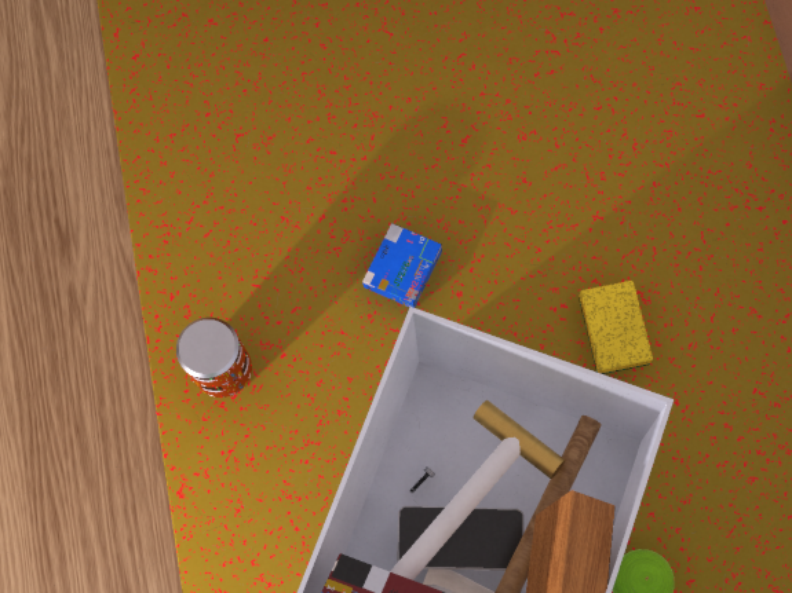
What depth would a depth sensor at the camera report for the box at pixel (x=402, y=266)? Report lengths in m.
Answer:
1.67
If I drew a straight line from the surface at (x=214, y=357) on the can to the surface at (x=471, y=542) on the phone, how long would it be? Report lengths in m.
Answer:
0.37
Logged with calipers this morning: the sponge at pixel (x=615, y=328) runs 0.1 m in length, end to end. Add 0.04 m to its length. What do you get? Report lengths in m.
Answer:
0.14
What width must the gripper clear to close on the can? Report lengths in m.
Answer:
0.07
